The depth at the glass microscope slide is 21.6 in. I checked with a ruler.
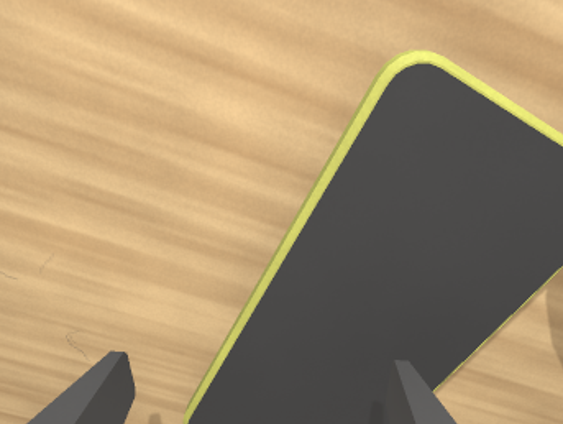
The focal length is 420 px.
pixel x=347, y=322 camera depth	4.6 in
